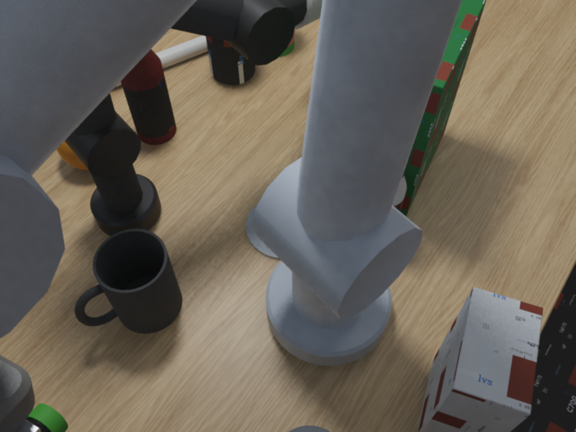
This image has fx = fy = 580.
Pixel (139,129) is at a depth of 81 cm.
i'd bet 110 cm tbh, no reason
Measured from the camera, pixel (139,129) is 81 cm away.
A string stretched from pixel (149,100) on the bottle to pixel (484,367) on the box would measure 52 cm.
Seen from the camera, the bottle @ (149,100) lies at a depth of 76 cm.
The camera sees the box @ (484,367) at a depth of 46 cm.
